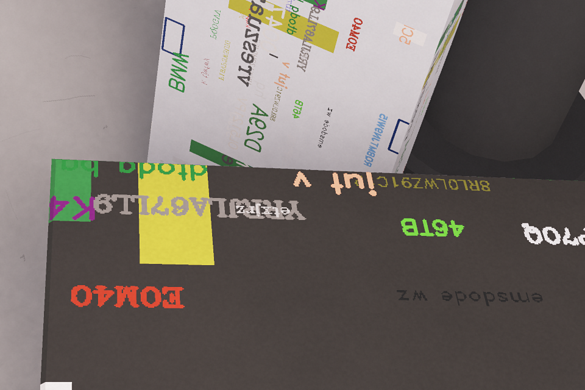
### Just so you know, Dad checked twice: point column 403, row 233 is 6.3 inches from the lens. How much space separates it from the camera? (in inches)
6.3 inches

